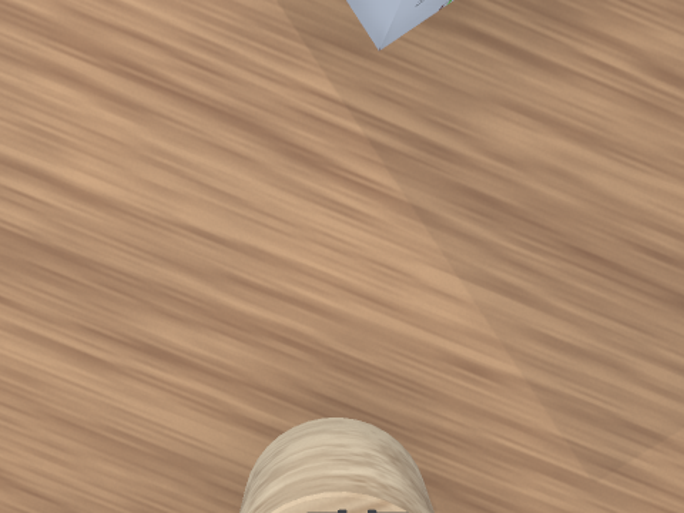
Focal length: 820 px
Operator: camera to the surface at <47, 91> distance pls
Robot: Somewhere near 233 millimetres.
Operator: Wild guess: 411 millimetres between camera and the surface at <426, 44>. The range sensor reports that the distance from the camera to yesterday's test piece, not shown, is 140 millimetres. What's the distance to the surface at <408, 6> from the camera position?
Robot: It's roughly 183 millimetres from the lens.
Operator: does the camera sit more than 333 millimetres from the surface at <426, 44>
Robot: No
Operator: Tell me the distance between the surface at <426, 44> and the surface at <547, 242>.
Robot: Around 67 millimetres.
